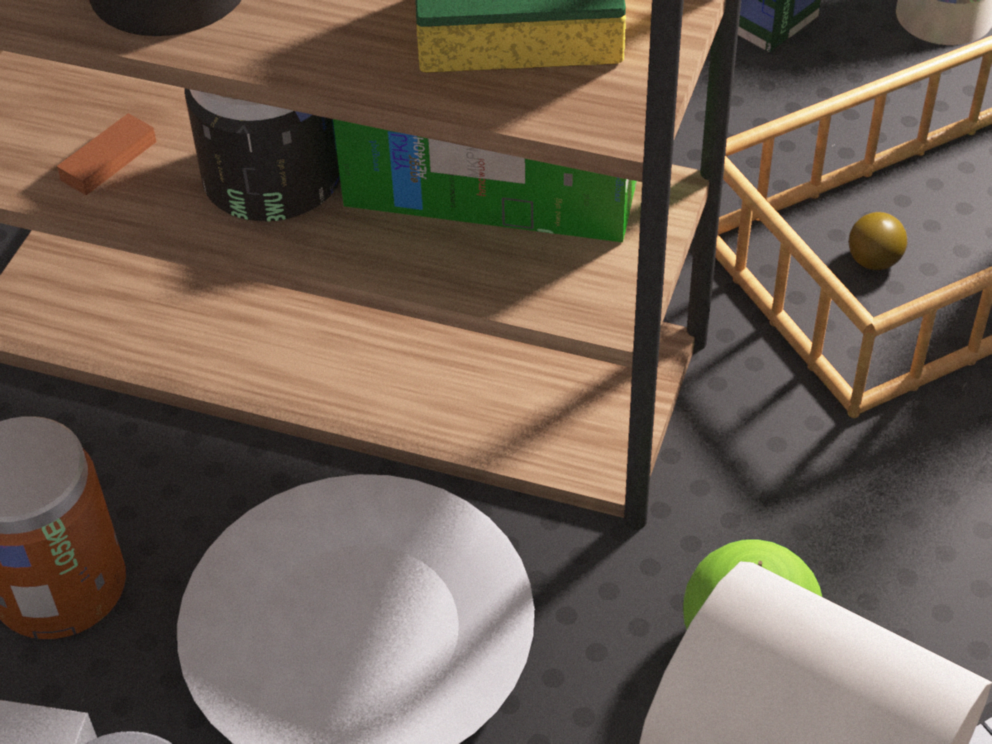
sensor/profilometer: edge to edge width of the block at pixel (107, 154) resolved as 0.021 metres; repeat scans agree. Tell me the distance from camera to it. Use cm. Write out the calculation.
True size = 2.1 cm (as stated)
Endpoints: (95, 138), (119, 170)
Size in the image = sqrt((119 - 95)**2 + (170 - 138)**2) = 40 px
Focal length ~ 1790 px
Distance from the camera = focal length * true size / size in the image = 1790 * 2.1 / 40 = 94.0 cm
